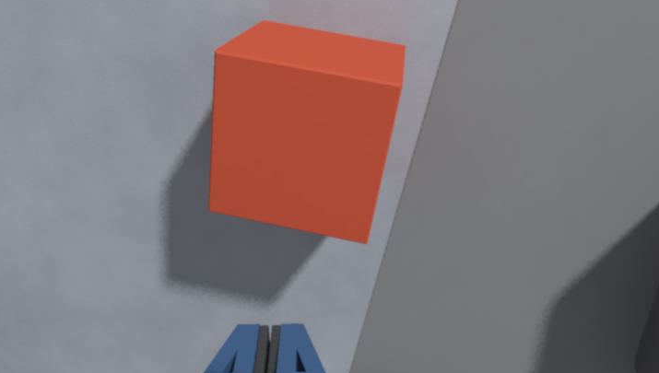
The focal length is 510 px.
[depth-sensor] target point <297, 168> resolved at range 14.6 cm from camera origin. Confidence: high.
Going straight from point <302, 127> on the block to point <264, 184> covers 2.2 cm.
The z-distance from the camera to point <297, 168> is 14.6 cm.
